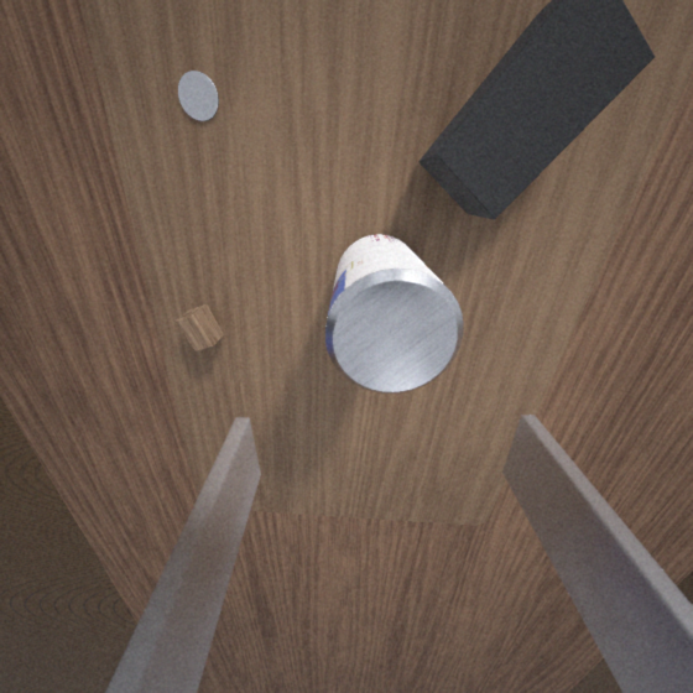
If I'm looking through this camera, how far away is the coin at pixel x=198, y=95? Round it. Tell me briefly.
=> Looks like 20cm.
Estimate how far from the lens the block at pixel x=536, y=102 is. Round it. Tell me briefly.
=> It's about 16cm away.
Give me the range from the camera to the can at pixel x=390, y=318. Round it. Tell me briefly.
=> It's about 14cm away.
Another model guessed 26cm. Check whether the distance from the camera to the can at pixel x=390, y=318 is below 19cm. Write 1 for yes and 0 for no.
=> 1
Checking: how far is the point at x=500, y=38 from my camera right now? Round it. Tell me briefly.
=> I'd estimate 18cm.
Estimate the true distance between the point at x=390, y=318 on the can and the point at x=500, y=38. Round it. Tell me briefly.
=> roughly 19cm
